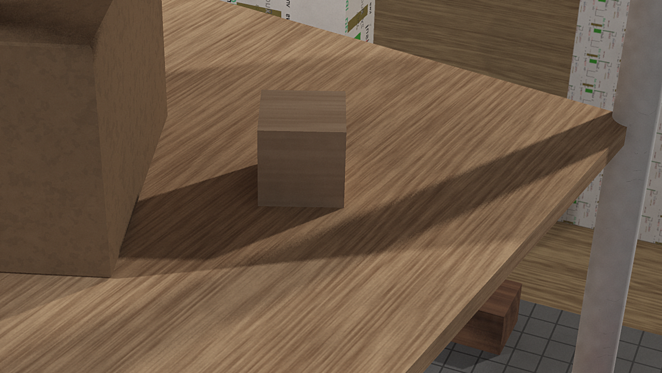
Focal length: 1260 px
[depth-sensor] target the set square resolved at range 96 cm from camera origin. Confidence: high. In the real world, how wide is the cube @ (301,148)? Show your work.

Distance: about 42.3 cm
Opposite edges: (257, 147), (345, 149)
Span in the image = sqrt((345 - 257)^2 + (149 - 147)^2) = 88 px
Actual span = distance * span in the image / focal length = 42.3 * 88 / 1260 = 3.0 cm
